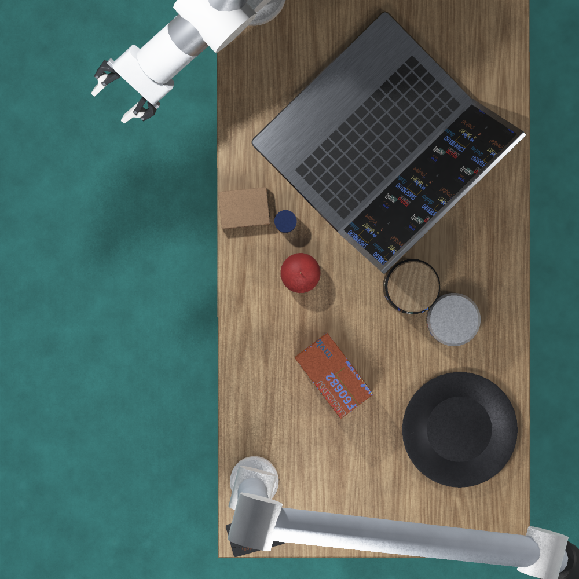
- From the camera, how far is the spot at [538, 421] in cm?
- 426 cm
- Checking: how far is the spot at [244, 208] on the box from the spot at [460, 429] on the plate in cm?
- 50 cm
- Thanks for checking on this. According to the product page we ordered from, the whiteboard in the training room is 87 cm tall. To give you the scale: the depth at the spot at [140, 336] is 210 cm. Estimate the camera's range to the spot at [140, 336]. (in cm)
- 210 cm
